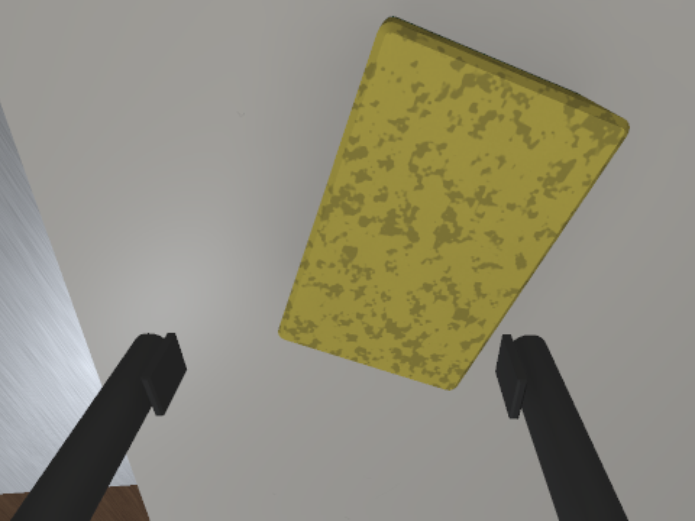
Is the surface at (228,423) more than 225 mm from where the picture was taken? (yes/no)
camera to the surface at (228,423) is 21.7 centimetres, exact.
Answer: no
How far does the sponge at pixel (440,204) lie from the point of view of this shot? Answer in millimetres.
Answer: approx. 111 mm
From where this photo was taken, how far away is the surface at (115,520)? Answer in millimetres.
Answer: approx. 1390 mm
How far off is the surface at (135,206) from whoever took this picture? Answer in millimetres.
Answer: approx. 160 mm
